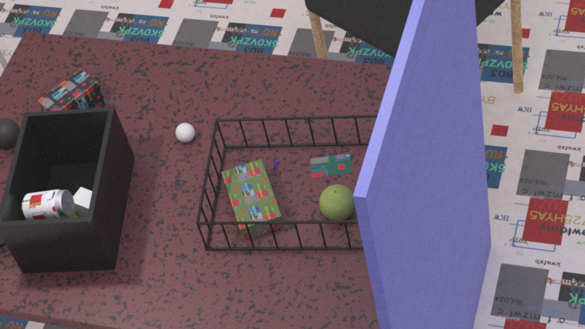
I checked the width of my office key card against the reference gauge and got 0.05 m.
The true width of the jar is 0.06 m.
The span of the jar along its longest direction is 0.11 m.
